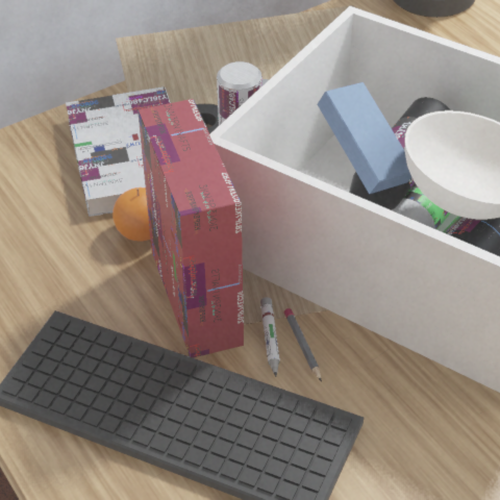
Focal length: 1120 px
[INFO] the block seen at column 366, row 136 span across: 5.7 cm
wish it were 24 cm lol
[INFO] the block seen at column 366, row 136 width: 5.7 cm
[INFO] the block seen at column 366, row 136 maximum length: 12.5 cm
